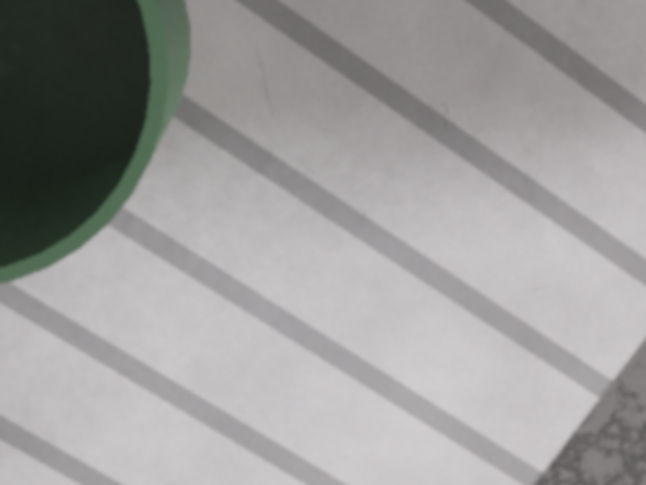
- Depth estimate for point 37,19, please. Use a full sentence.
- Point 37,19 sits 288 mm from the camera.
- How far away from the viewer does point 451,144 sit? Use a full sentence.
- In camera coordinates, point 451,144 has a depth of 308 mm.
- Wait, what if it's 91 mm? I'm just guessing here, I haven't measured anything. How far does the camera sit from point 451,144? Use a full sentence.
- Point 451,144 sits 308 mm from the camera.
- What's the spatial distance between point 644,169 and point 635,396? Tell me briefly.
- Straight-line distance, point 644,169 to point 635,396: 977 mm.
